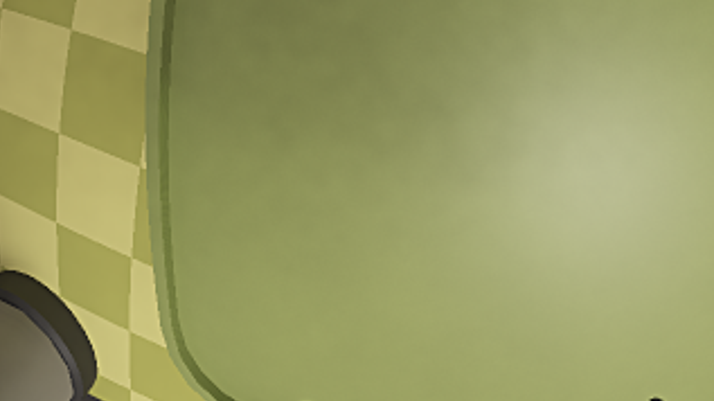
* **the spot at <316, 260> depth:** 21.3 centimeters.
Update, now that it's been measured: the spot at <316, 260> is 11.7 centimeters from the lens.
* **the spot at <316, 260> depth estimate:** 11.7 centimeters.
